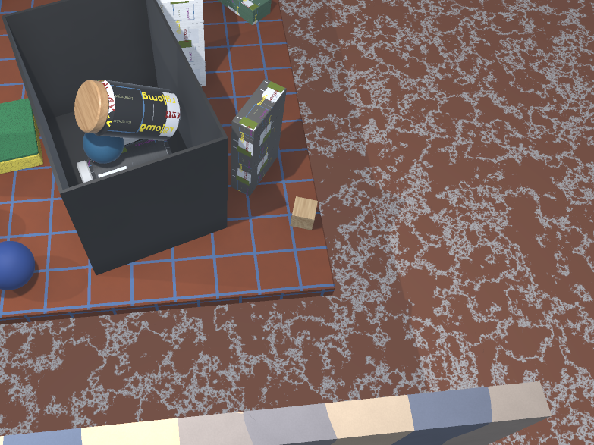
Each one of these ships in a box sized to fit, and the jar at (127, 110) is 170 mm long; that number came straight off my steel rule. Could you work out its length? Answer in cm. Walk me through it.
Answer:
Physical size: about 17.0 cm (as stated)
No estimate is needed, so the answer is 17.0 cm.
